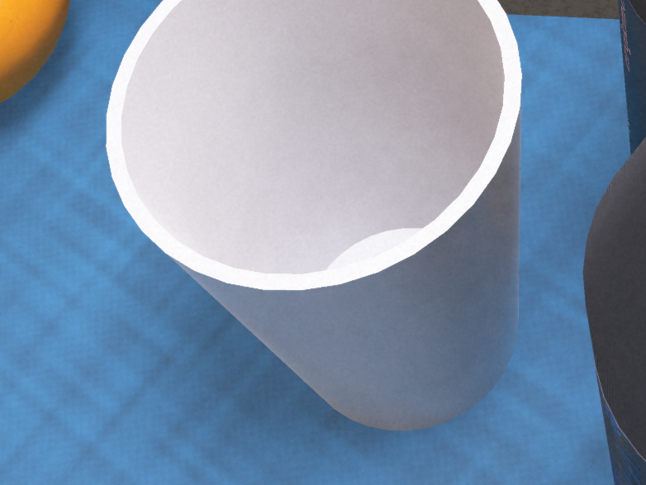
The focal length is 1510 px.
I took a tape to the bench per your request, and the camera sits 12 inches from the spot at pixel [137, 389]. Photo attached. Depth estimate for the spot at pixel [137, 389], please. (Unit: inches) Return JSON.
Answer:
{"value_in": 12}
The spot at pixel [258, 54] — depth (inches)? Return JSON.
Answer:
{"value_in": 10}
